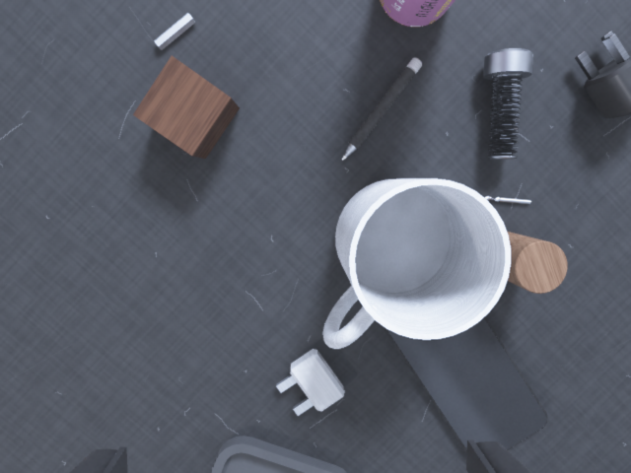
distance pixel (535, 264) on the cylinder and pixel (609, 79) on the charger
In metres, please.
0.132 meters.

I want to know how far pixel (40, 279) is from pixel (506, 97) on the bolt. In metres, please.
0.353 meters.

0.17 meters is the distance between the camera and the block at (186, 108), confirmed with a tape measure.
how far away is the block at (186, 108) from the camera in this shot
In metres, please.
0.17 meters.

